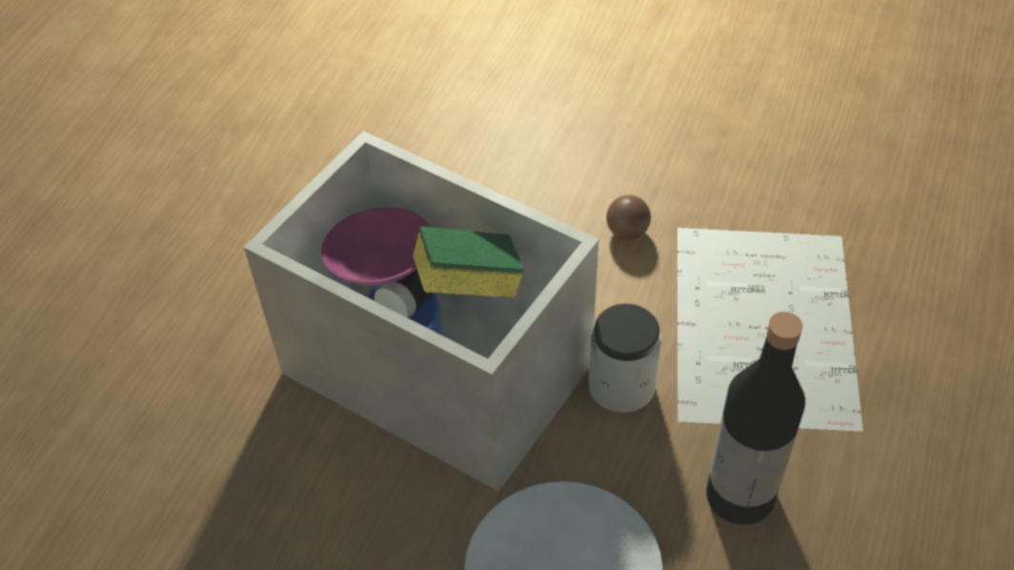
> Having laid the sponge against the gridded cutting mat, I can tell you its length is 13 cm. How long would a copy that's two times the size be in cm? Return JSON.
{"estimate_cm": 26}
